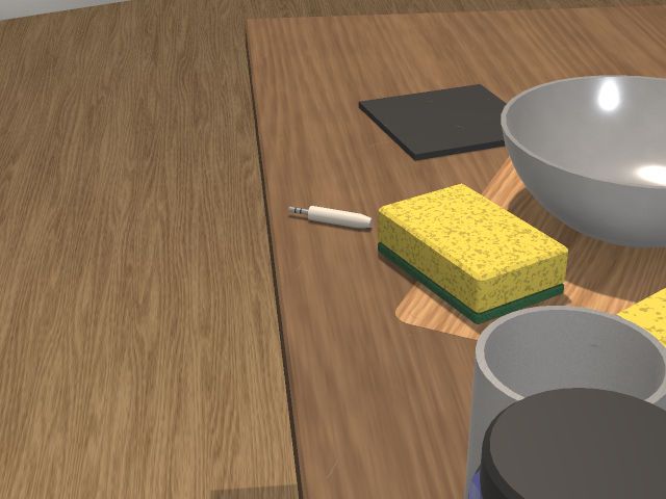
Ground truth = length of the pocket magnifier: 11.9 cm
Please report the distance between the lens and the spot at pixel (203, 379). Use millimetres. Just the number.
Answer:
1763
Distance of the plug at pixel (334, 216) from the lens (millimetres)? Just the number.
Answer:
682
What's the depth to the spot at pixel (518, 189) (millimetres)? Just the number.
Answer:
728
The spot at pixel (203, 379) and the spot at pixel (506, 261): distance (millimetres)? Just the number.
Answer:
1224
